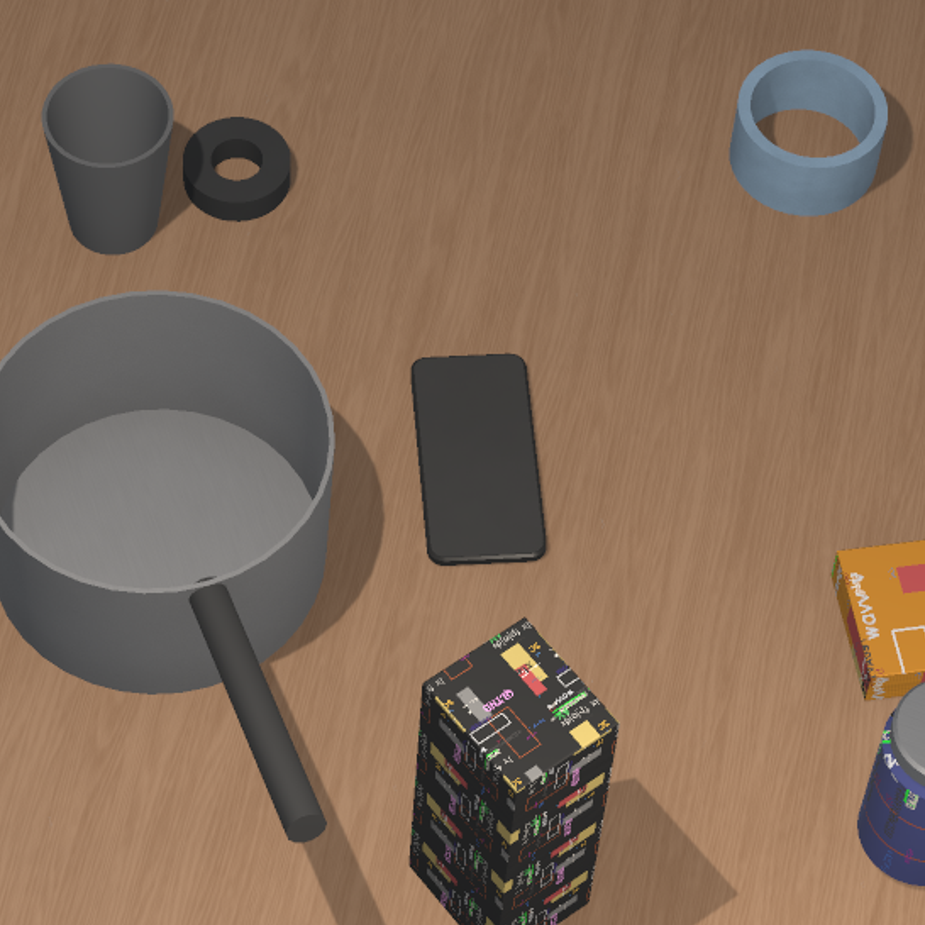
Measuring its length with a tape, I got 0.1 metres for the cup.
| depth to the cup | 1.9 metres |
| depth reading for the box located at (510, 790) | 1.5 metres |
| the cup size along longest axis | 0.1 metres |
